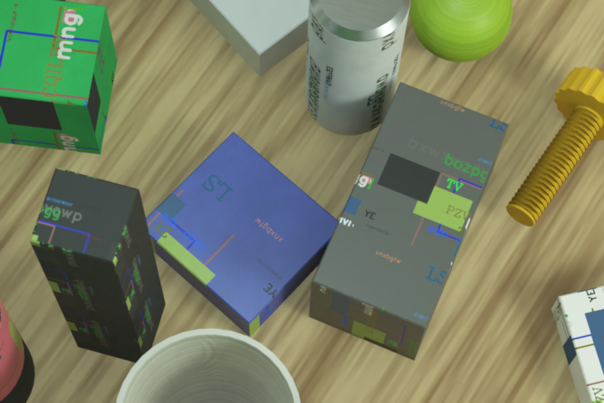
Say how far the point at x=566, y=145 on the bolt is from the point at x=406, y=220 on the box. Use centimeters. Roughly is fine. 12 cm.
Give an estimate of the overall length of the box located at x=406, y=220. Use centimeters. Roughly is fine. 14 cm.
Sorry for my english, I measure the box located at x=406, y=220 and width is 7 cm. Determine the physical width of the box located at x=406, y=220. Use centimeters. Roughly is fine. 7 cm.
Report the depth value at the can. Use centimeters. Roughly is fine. 88 cm.
